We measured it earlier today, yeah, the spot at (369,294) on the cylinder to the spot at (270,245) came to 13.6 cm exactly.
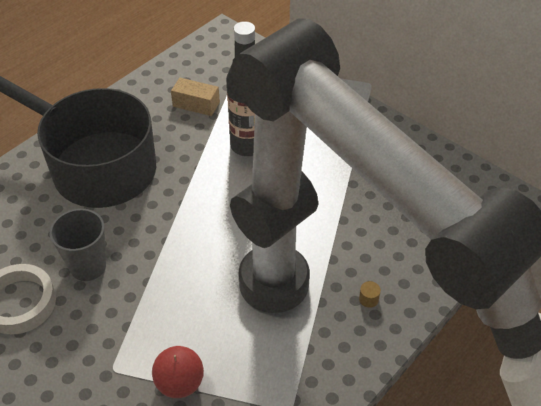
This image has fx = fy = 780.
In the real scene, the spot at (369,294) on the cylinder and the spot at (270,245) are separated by 13.6 cm, point to point.
